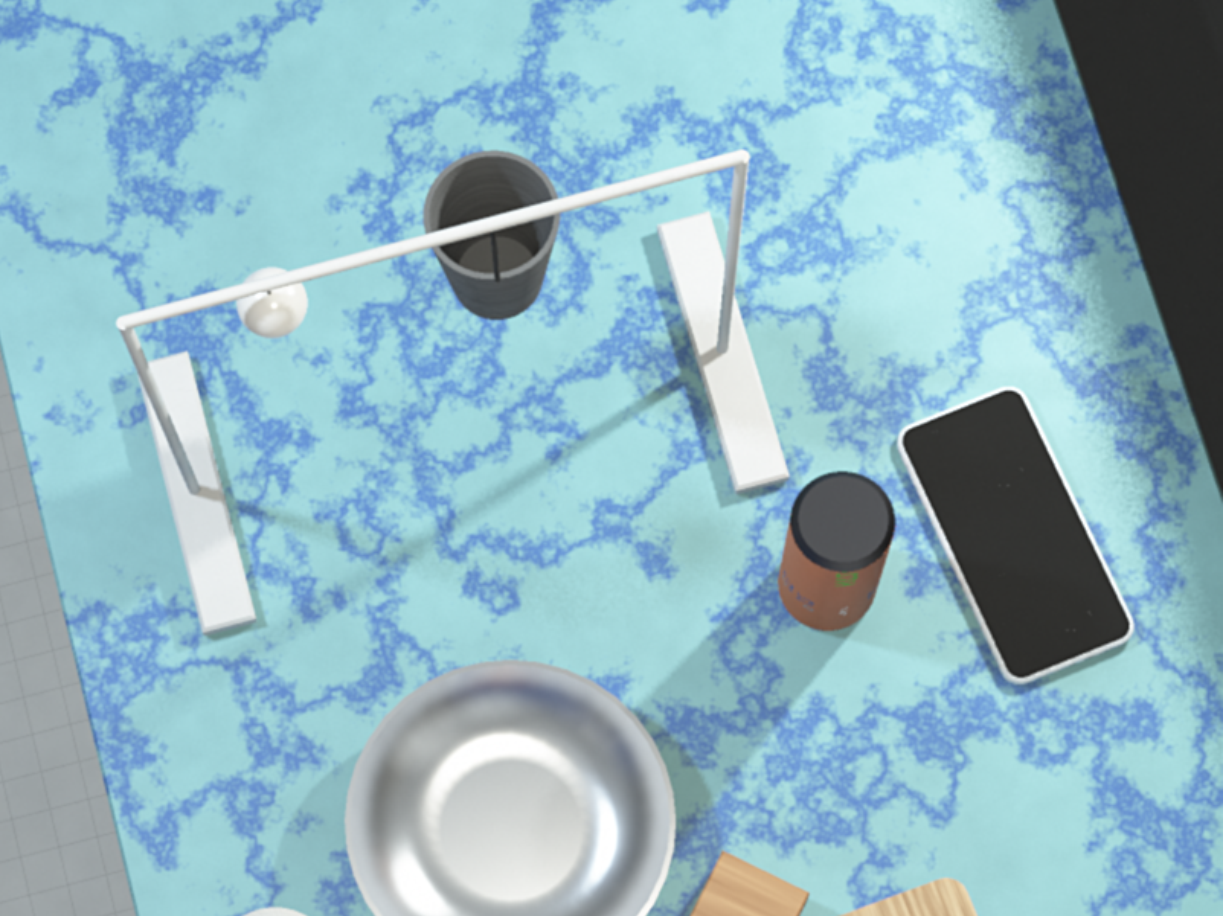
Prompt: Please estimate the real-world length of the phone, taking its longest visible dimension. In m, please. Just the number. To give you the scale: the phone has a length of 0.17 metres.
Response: 0.17

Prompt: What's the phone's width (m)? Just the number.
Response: 0.08

